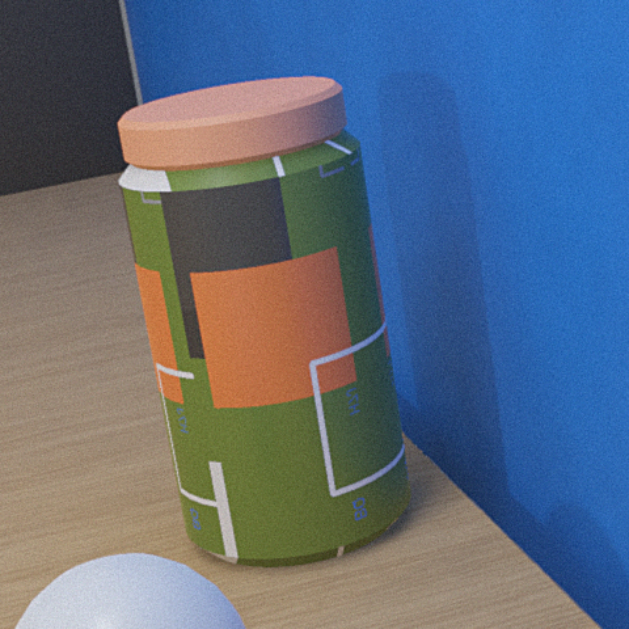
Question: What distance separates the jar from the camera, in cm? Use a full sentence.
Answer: The z-distance from the camera to the jar is 46.2 centimetres.

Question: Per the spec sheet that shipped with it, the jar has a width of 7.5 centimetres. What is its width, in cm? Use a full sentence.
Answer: The jar measures 7.5 centimetres across.

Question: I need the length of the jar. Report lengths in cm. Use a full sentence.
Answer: The overall length of the jar works out to 15.6 centimetres.

